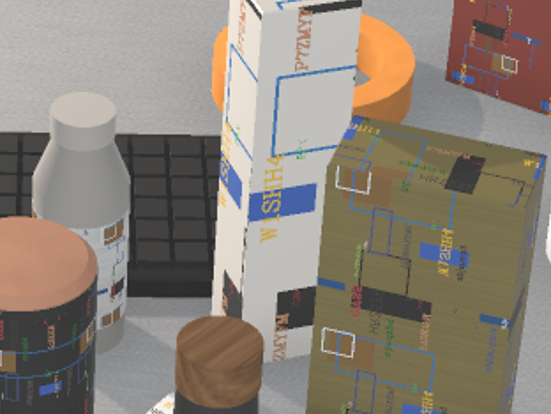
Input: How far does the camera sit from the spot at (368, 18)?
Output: about 153 cm
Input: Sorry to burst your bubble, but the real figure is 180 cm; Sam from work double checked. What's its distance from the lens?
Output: 180 cm
